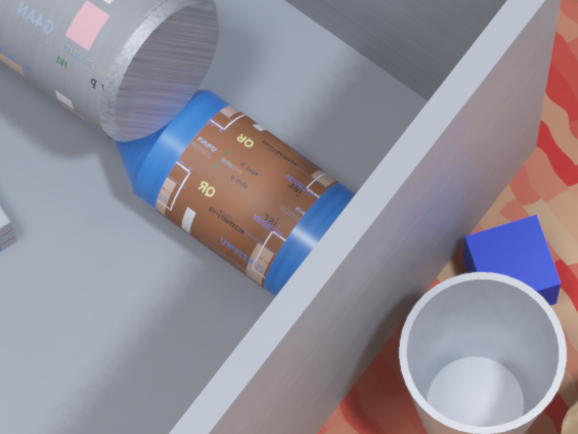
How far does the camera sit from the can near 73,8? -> 1.48 metres
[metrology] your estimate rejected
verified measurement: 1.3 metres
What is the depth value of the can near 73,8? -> 1.3 metres
